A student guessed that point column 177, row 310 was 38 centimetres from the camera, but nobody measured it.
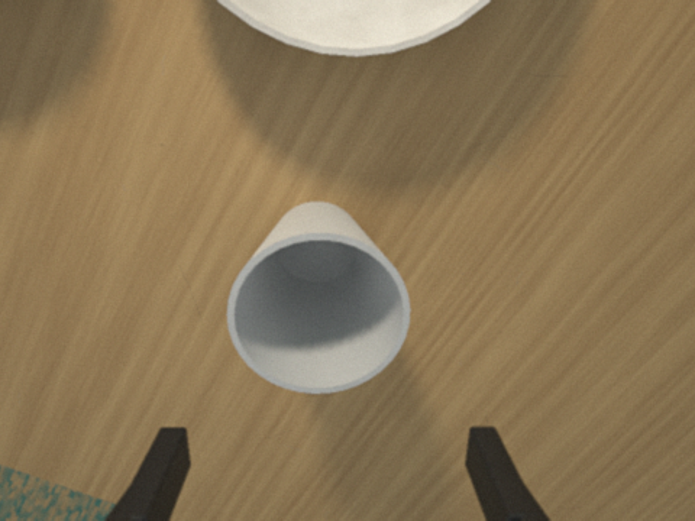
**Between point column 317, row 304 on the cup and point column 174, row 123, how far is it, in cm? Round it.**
about 13 centimetres

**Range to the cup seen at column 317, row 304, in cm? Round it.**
about 26 centimetres

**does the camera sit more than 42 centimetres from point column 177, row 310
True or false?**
false

